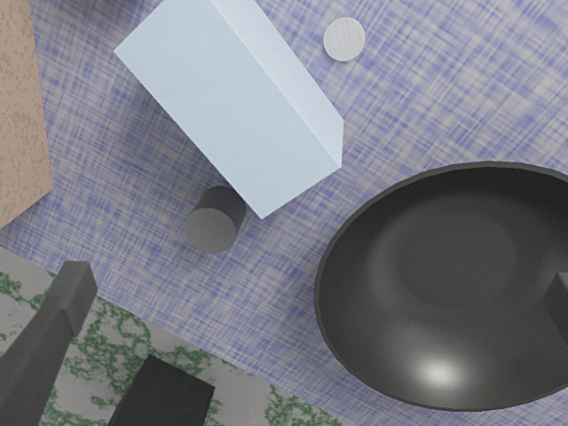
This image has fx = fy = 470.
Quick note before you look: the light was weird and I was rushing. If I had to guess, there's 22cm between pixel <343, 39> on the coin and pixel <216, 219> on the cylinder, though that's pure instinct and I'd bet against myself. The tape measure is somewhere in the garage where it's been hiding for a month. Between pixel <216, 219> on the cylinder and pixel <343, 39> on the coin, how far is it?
about 12.1cm
